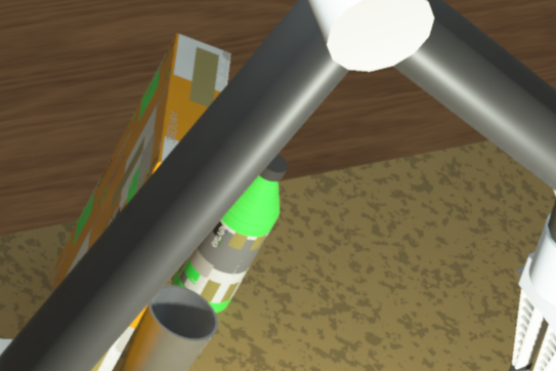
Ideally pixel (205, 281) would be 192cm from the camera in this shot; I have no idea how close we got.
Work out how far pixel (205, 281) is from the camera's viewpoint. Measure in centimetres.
386cm

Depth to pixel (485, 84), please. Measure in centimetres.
320cm

